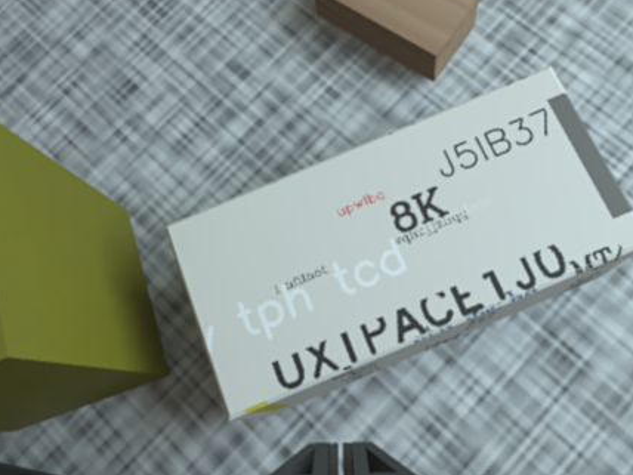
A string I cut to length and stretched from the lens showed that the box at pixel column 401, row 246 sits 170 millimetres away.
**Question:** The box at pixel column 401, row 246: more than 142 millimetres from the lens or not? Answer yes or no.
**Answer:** Yes

